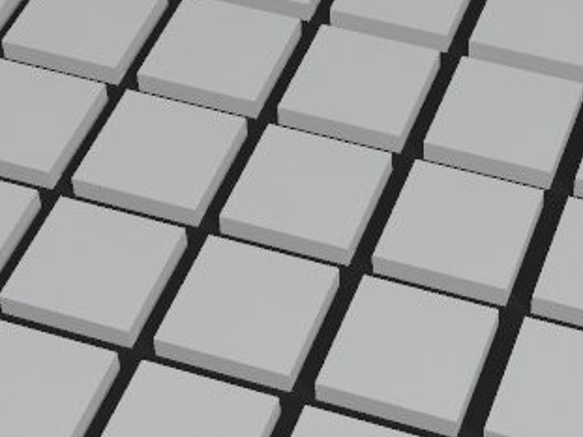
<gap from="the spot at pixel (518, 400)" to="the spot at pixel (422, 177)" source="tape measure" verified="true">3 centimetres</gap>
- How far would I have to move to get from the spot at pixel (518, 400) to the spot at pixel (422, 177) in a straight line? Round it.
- 3 centimetres.
